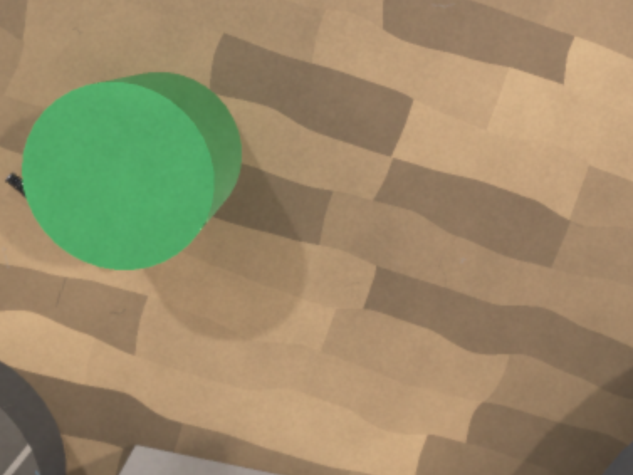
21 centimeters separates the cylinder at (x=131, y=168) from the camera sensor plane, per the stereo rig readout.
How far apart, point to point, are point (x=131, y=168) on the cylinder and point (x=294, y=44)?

6.5 centimeters

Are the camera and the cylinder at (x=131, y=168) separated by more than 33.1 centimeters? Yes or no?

no

